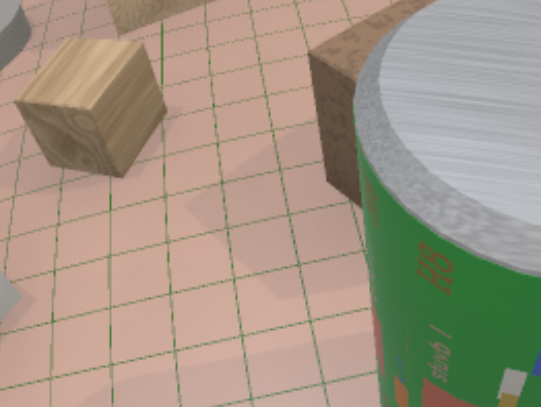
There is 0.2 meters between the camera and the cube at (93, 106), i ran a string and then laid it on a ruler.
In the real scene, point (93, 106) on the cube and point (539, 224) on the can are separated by 0.162 meters, point to point.
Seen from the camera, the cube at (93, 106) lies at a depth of 0.2 meters.
